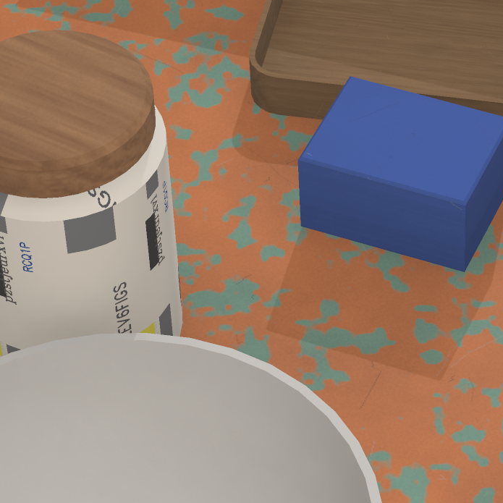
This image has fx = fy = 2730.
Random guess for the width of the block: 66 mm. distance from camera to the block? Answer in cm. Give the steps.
Real span ~ 7.0 cm
Edge pixels: (307, 144), (502, 199)
Apparent span = sqrt((502 - 307)**2 + (199 - 144)**2) = 203 px
Depth = focal length * real span / apparent span = 2730 * 7.0 / 203 = 94.1 cm
